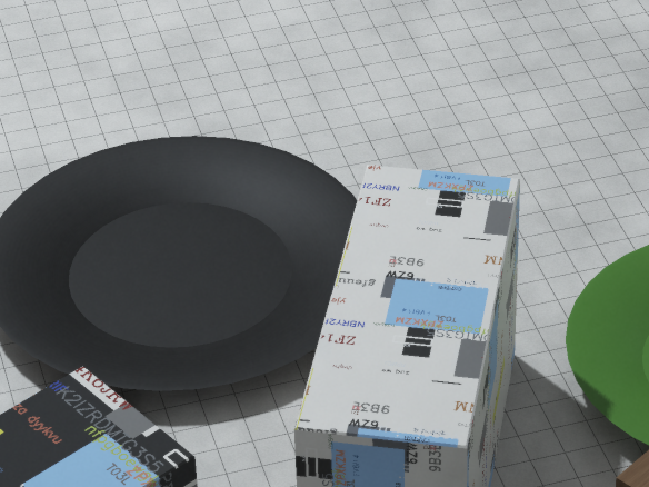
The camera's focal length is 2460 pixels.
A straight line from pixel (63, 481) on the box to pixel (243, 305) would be 0.158 m long.
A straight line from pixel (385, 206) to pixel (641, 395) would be 0.148 m long.
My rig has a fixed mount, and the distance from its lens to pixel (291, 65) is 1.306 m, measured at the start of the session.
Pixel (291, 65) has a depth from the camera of 1.306 m.
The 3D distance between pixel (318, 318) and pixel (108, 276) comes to 0.109 m.
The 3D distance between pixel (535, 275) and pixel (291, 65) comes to 0.211 m.
